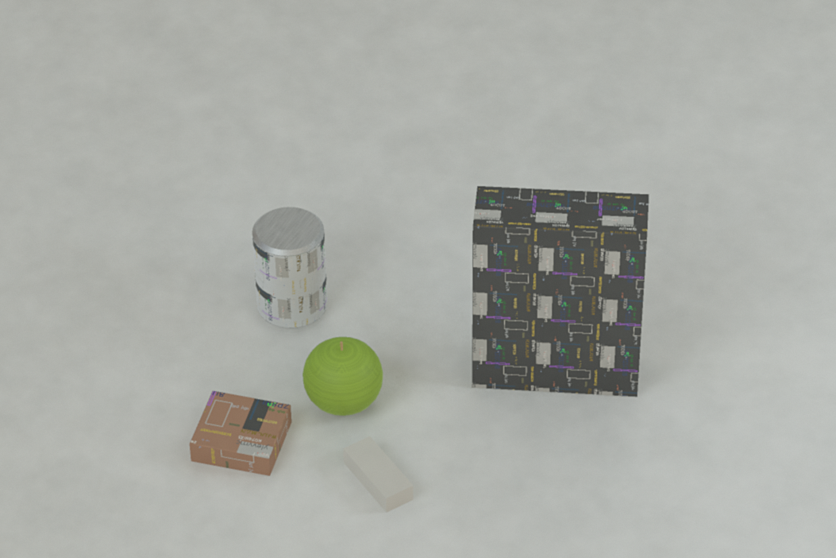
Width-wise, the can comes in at 0.07 metres.
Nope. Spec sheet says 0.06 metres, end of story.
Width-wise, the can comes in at 0.06 metres.
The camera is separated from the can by 2.38 metres.
